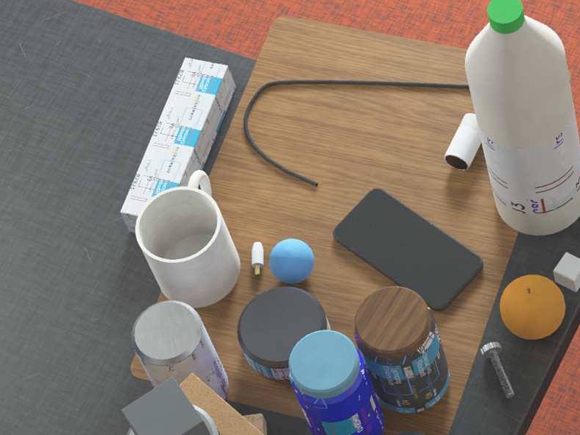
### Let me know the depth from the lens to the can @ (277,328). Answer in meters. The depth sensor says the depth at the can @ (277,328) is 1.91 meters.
1.91 meters

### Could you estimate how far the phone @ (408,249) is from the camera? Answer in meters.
1.95 meters

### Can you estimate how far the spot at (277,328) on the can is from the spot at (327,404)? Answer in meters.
0.14 meters

